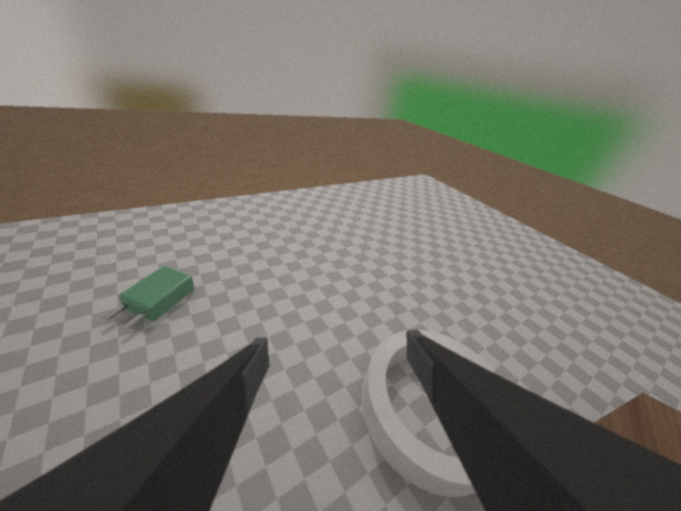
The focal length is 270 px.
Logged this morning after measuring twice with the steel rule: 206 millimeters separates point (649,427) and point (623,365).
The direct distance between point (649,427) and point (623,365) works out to 206 millimeters.
